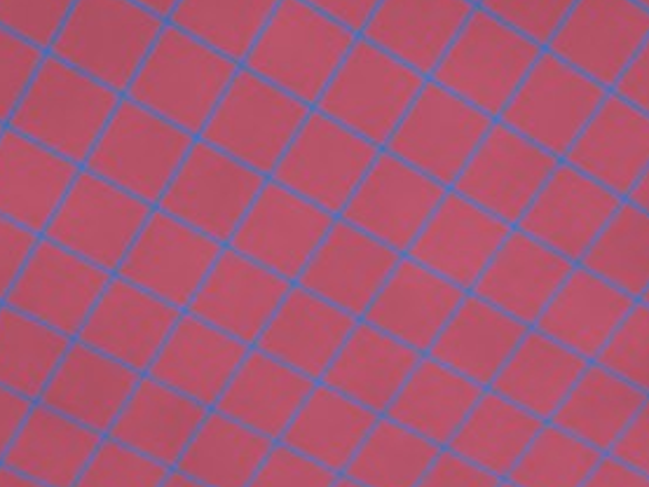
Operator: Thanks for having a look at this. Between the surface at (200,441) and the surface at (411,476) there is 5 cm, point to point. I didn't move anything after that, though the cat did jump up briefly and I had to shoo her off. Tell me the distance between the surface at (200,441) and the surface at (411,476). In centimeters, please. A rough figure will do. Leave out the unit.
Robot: 5
